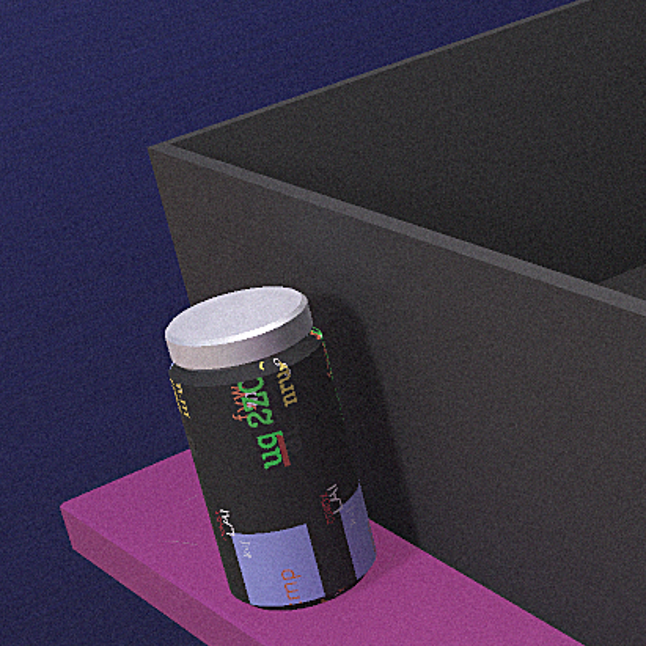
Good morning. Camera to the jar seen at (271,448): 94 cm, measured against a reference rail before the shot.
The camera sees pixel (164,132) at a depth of 137.4 cm.
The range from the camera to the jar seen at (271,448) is 94 cm.
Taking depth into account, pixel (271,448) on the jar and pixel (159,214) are 46.8 cm apart.
